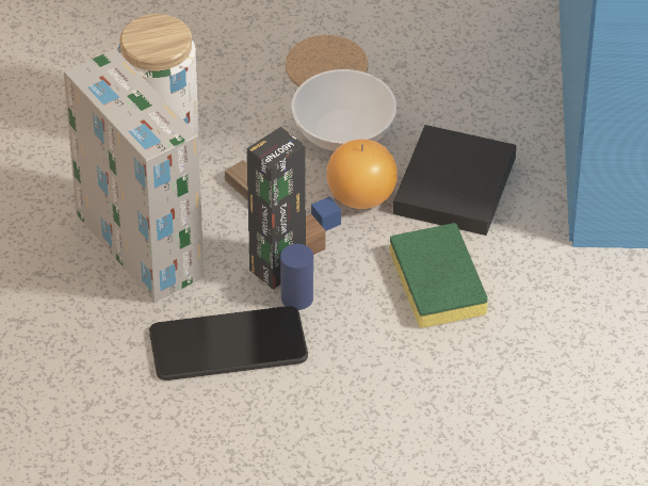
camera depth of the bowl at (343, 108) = 3.19 m
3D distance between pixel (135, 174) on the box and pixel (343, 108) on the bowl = 0.38 m
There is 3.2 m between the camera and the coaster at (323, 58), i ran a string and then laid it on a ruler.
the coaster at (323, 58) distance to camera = 3.2 m
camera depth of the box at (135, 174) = 2.84 m
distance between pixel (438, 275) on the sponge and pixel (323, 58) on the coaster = 0.36 m
